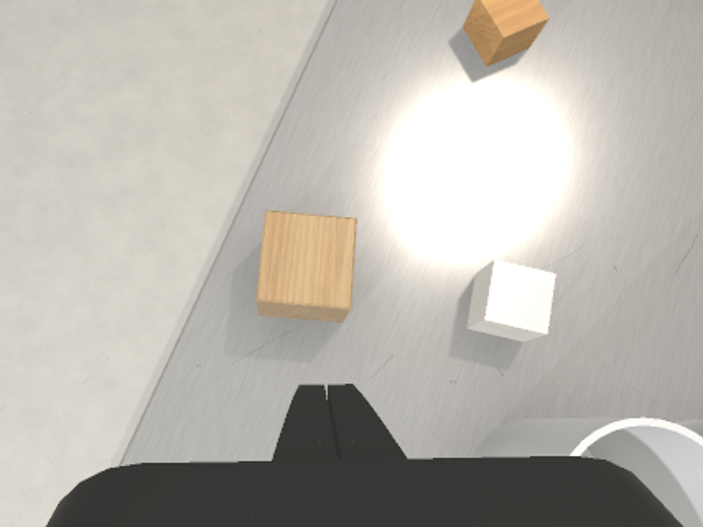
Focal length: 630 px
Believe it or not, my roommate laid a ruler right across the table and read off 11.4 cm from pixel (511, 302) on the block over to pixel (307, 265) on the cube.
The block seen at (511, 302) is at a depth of 35.1 cm.
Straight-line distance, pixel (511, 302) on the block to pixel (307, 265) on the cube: 11.4 cm.
